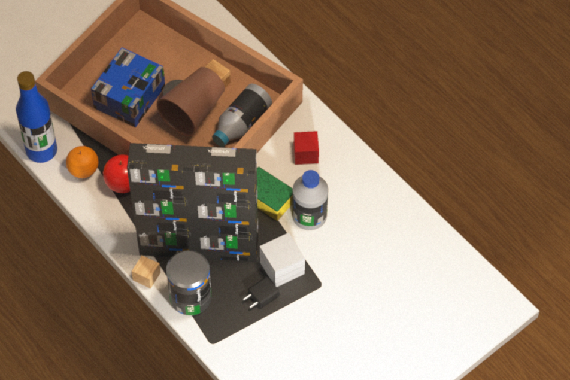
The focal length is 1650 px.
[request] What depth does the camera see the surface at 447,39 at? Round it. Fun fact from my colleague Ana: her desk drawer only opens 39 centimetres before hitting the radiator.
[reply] 425 centimetres.
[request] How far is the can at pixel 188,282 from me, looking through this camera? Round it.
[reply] 281 centimetres.
